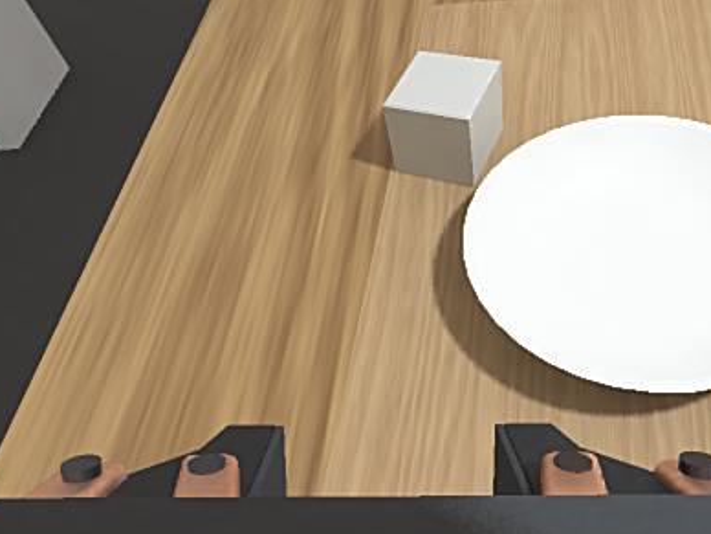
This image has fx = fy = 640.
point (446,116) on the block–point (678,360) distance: 10 centimetres
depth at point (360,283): 21 centimetres
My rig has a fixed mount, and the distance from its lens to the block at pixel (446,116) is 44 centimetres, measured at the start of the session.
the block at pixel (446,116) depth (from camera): 44 centimetres
